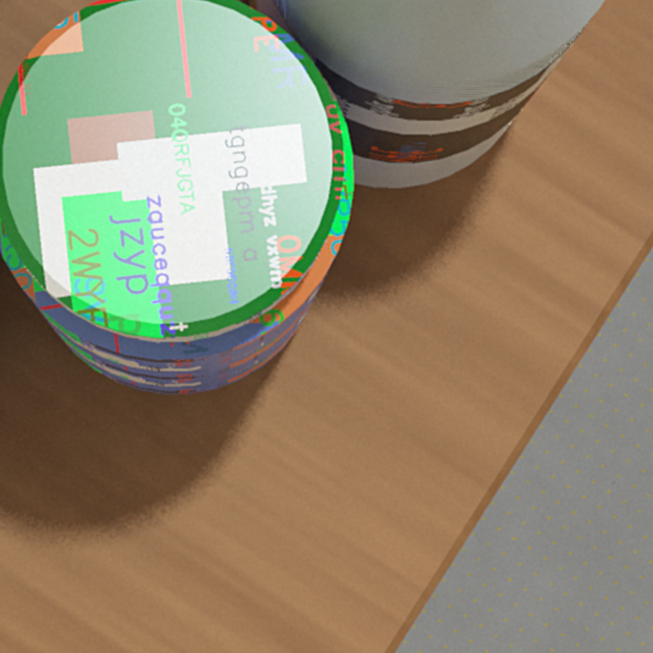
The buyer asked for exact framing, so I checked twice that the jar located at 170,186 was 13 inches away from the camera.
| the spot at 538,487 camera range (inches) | 42.3 |
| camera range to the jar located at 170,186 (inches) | 13 |
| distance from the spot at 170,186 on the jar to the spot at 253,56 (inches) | 0.7 |
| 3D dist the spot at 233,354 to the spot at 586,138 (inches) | 4.2 |
